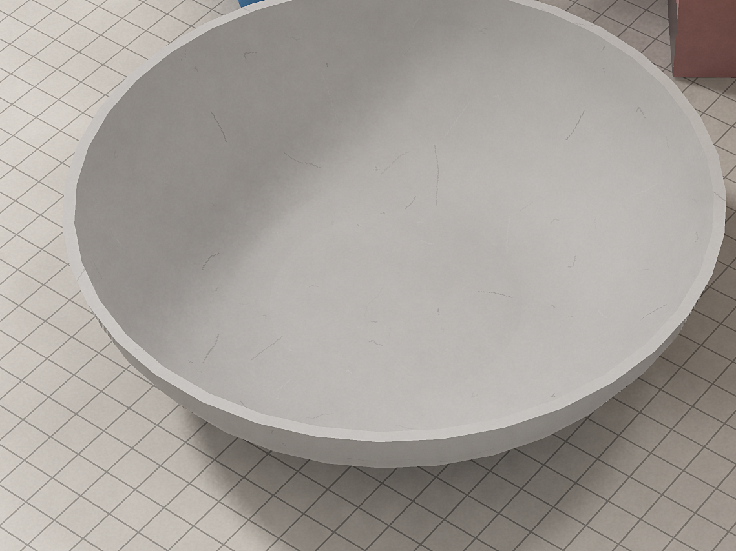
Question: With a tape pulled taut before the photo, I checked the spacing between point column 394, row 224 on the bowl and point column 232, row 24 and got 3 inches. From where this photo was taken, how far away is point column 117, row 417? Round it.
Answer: 27 inches.

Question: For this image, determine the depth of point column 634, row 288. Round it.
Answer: 27 inches.

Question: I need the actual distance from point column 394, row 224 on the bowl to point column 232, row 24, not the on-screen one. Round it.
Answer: 3 inches.

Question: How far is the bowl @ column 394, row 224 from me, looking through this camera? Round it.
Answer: 28 inches.

